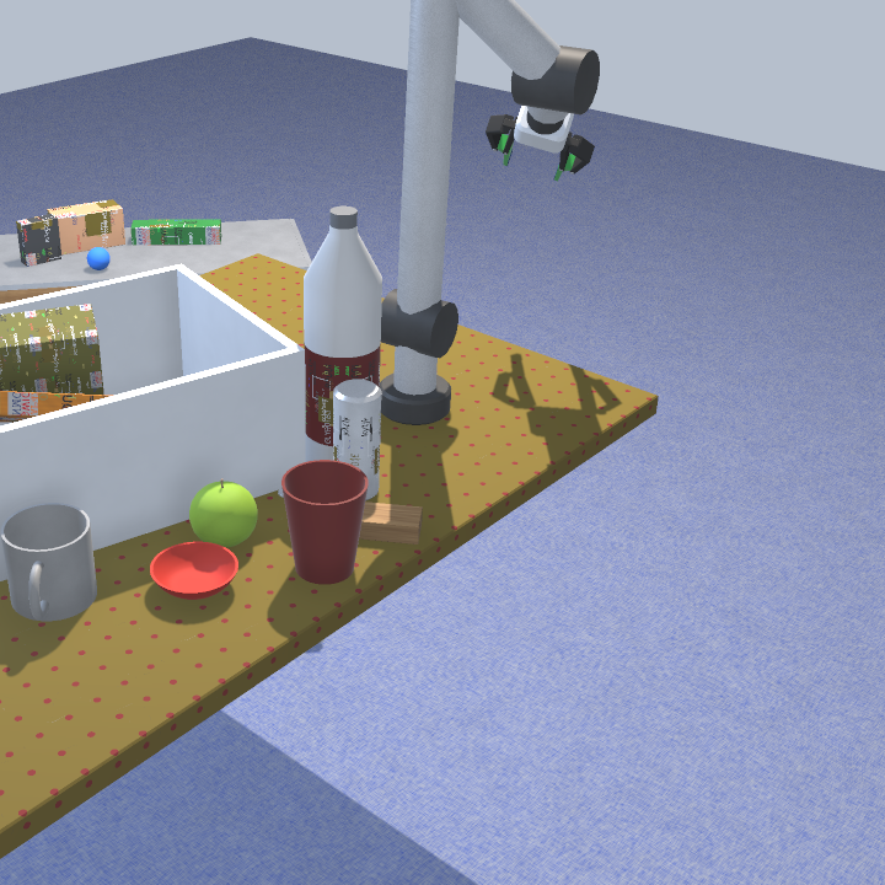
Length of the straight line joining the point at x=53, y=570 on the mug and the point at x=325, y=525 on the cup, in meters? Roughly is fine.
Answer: Looks like 0.3 metres.
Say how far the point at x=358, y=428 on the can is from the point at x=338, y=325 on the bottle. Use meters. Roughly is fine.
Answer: They're about 0.1 metres apart.
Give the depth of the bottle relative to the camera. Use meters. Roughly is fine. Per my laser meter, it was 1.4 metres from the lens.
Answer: The depth is 1.4 metres.
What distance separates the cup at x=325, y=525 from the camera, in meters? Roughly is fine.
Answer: The camera is 1.3 metres from the cup at x=325, y=525.
